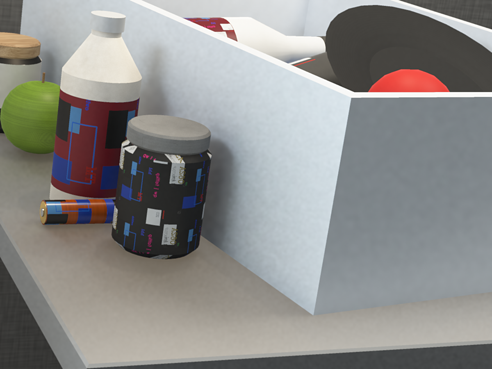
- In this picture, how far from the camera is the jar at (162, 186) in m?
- approximately 0.923 m
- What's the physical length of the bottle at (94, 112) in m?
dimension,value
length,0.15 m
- 0.15 m
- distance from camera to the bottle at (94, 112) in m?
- approximately 0.92 m
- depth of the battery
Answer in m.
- approximately 0.907 m
